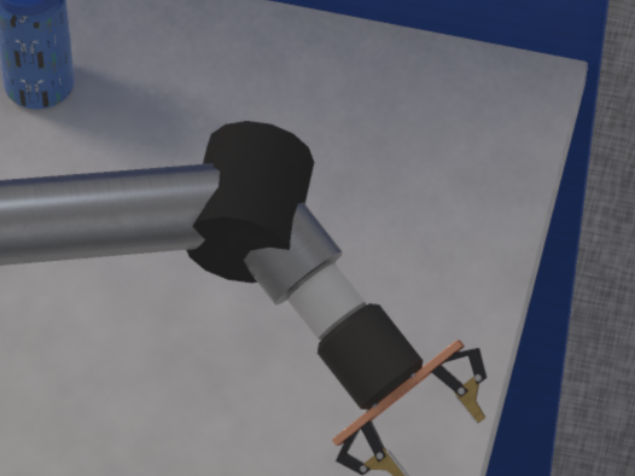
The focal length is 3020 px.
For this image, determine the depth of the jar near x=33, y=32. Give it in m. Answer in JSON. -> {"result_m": 2.57}
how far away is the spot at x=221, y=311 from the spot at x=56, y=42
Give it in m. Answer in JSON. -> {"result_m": 0.28}
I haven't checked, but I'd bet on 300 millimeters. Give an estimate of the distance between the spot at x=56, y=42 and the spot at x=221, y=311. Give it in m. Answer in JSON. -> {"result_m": 0.28}
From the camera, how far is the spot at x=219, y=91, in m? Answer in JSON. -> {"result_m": 2.68}
